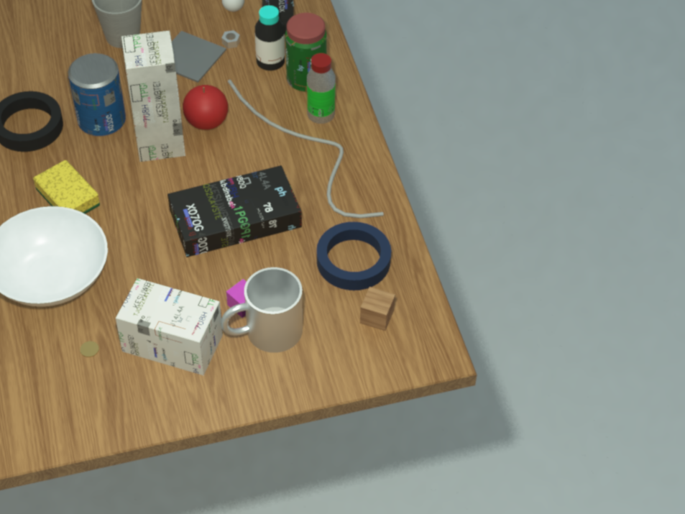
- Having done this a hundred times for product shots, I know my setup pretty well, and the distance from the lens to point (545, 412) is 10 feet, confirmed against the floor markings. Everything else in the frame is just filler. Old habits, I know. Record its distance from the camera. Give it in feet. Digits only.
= 10
